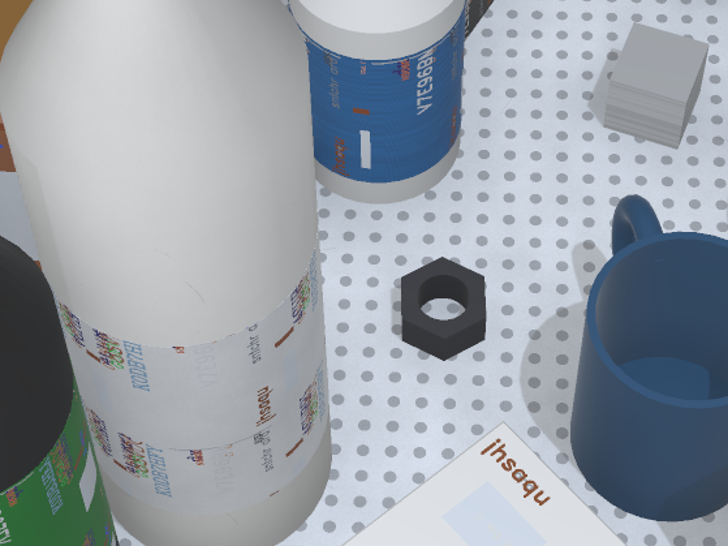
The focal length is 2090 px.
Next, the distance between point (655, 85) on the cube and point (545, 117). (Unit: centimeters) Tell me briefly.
Roughly 5 cm.
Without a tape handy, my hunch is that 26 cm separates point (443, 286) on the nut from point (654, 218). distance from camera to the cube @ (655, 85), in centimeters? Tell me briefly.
The depth is 83 cm.
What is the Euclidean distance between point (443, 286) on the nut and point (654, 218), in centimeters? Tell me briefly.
Approximately 10 cm.
